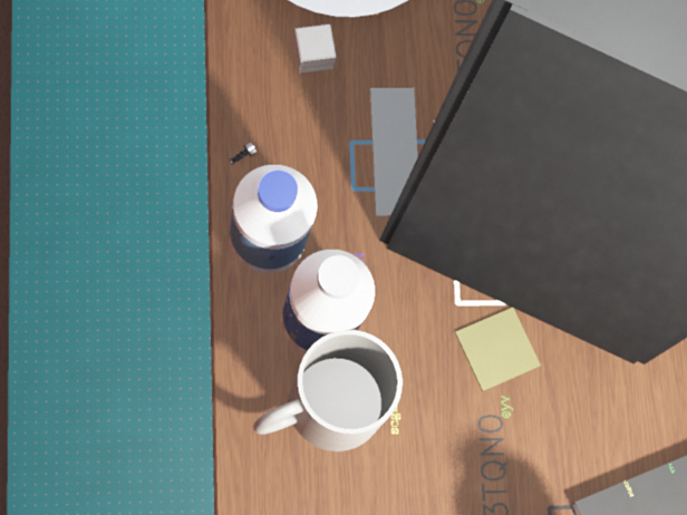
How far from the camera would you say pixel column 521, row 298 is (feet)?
~4.4 feet
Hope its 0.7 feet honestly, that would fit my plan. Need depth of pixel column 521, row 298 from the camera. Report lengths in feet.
~4.4 feet
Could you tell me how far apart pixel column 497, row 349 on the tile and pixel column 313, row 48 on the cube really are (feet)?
~1 foot
